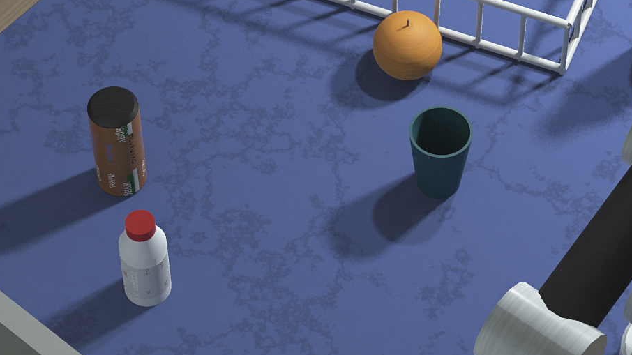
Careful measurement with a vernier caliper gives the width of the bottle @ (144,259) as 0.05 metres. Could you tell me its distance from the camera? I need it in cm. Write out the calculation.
True size ≈ 5.0 cm (from the question)
Opposite edges: (121, 260), (167, 255)
Size in pixels = √((167 - 121)² + (260 - 255)²) = 46 px
Focal length ≈ 2380 px
Distance = focal length · true size / size in pixels = 2380 · 5.0 / 46 = 258.7 cm
